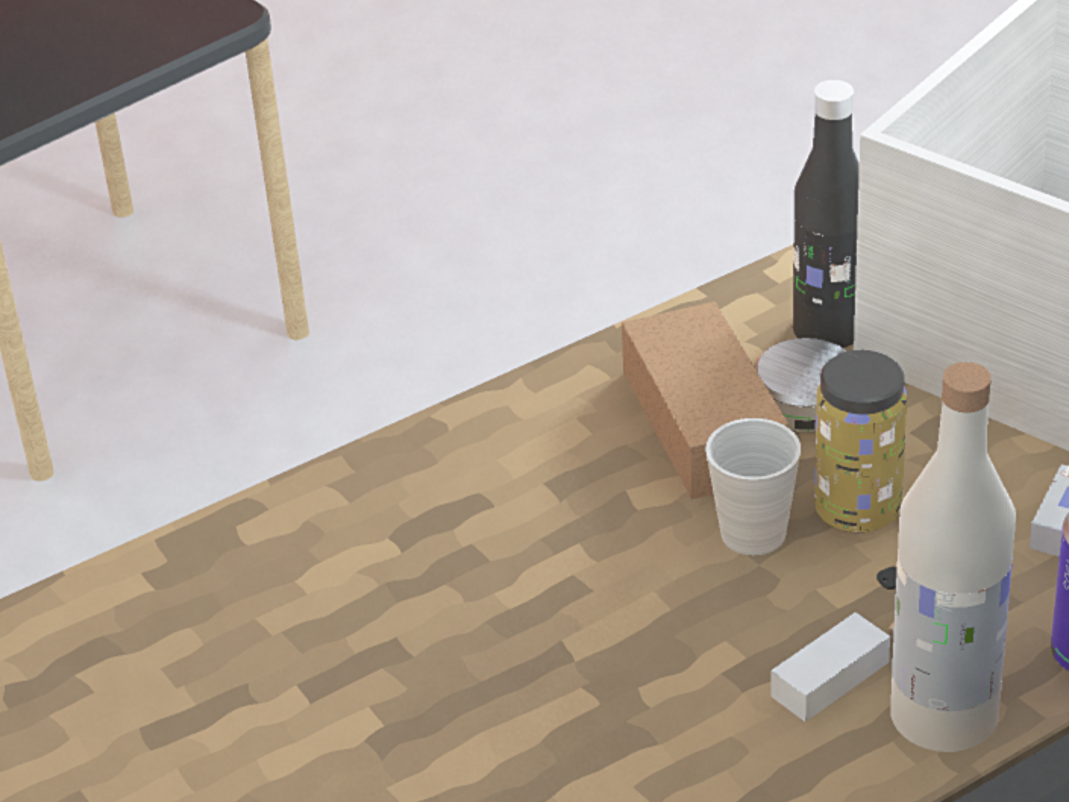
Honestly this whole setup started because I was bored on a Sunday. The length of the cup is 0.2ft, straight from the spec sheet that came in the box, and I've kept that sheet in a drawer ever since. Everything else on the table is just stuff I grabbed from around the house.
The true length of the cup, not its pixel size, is 0.2ft.
